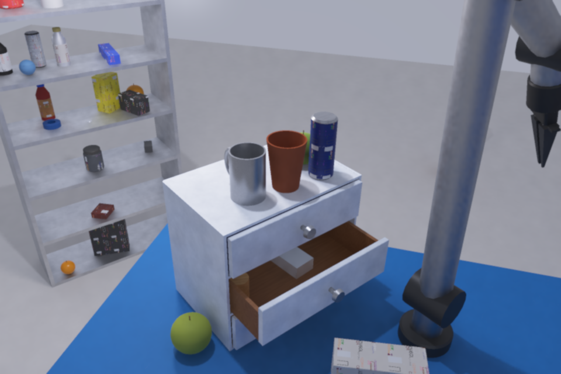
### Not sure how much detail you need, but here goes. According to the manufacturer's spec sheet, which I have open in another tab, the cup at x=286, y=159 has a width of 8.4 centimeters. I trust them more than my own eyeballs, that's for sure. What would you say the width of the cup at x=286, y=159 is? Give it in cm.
8.4 centimeters

